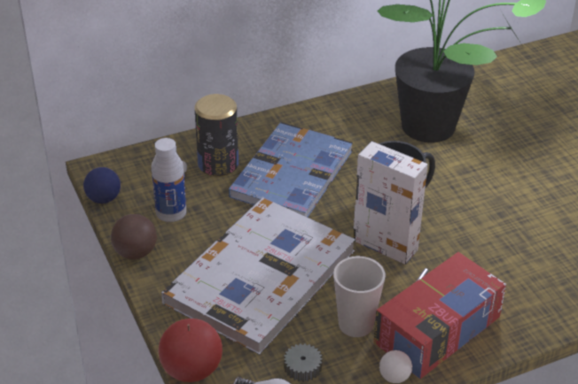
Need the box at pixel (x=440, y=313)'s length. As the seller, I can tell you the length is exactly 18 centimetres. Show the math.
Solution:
Real size = 18.0 cm, as given
Answer: 18.0 cm
